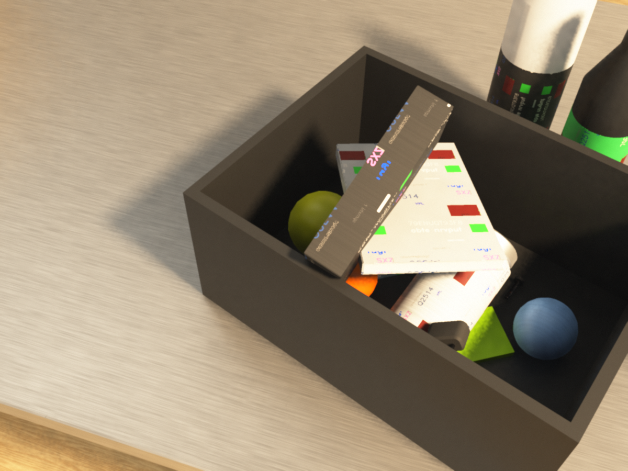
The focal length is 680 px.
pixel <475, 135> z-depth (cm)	76.6
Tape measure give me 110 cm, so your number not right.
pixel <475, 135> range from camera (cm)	110
